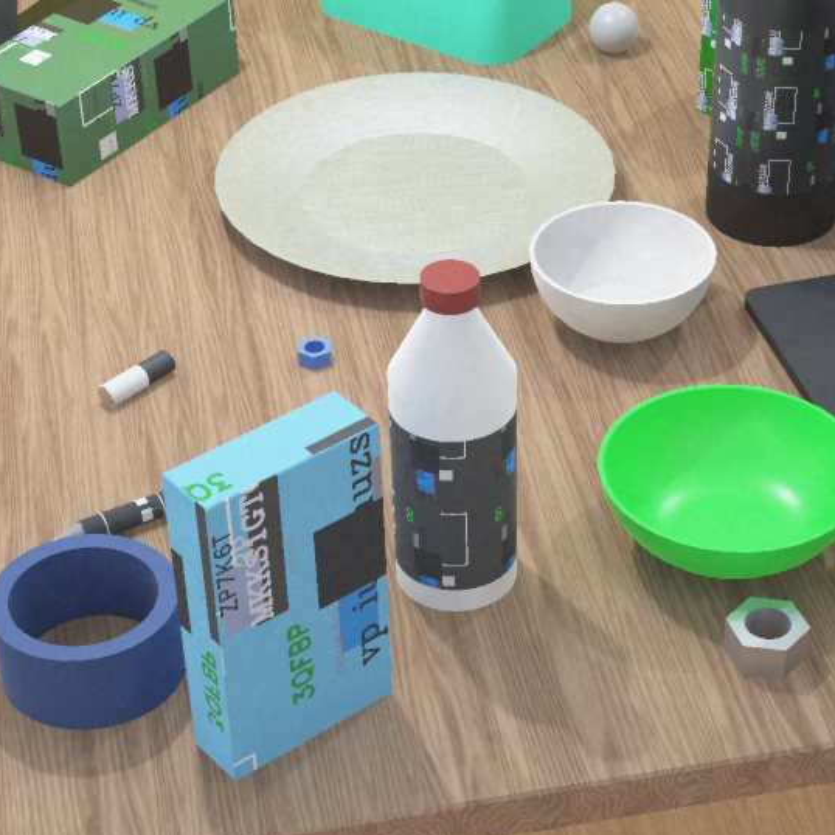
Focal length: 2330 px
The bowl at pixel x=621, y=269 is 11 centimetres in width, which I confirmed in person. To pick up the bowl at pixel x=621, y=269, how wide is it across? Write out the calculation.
Actual span = 11.0 cm (as stated)
So the width is 11.0 cm.
